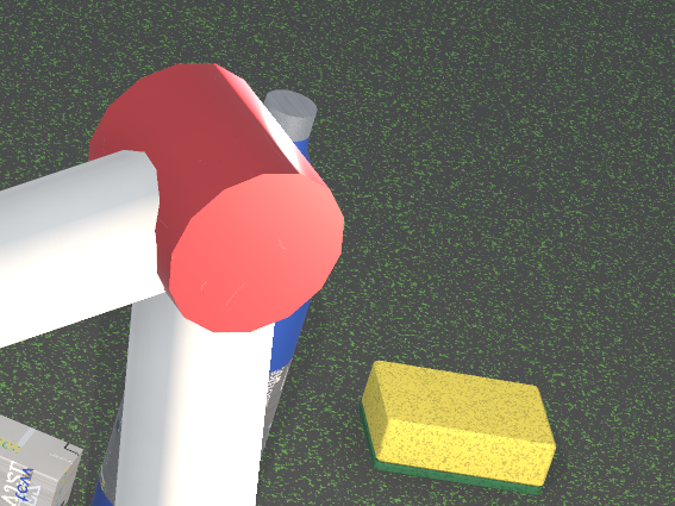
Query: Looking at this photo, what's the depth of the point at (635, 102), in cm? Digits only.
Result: 381
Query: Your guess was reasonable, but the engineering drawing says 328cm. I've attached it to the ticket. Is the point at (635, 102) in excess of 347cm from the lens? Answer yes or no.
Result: No
